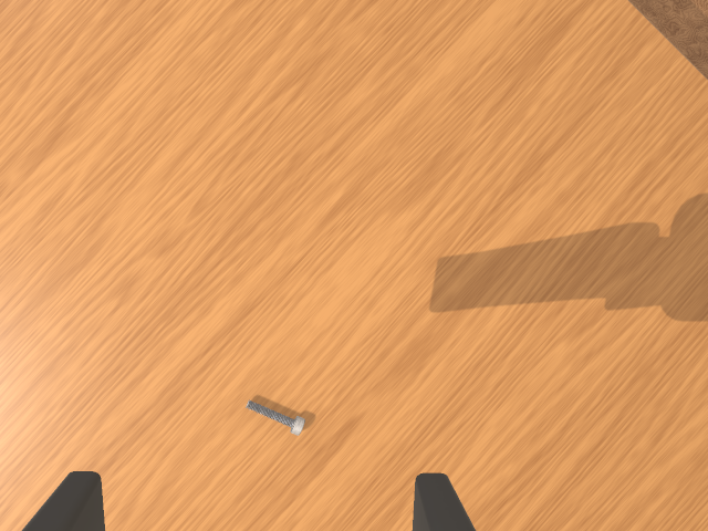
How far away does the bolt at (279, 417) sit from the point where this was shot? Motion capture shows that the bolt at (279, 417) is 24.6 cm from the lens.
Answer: 24.6 cm
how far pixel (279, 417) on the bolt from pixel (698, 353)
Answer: 18.7 cm
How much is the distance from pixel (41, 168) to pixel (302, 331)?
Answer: 12.6 cm
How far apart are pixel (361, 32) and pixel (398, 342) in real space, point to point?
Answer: 13.2 cm
